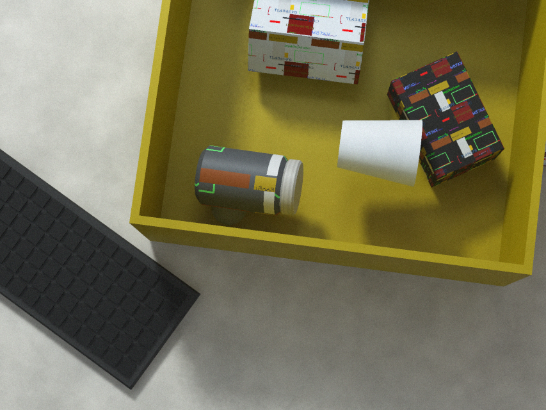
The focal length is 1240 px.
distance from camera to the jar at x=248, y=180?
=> 1.3 meters
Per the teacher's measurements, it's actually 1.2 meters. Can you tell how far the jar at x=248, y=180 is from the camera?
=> 1.2 meters
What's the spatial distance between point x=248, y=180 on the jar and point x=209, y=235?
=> 0.08 meters
